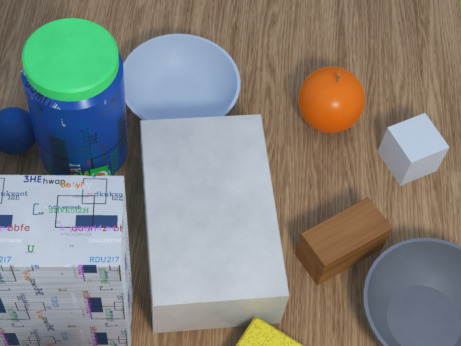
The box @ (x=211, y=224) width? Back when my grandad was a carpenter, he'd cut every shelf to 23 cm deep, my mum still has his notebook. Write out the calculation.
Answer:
Depth ≈ 67.5 cm
Opposite edges: (146, 226), (276, 218)
Apparent size = √((276 - 146)² + (226 - 218)²) = 130 px
Focal length ≈ 840 px
Physical size = depth × apparent size / focal length = 67.5 × 130 / 840 = 10.4 cm
